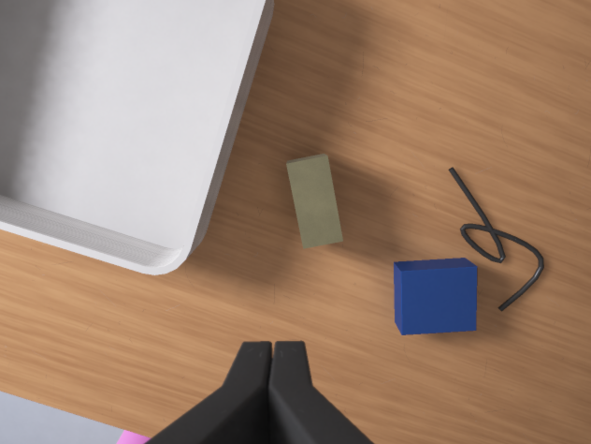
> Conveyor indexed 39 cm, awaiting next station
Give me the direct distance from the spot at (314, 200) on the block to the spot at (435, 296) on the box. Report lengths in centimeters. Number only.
16.3
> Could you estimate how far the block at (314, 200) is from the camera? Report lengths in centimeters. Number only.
40.4
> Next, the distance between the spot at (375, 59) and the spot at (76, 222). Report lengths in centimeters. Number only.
34.9
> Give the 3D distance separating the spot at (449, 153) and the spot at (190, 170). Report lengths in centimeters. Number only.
27.2
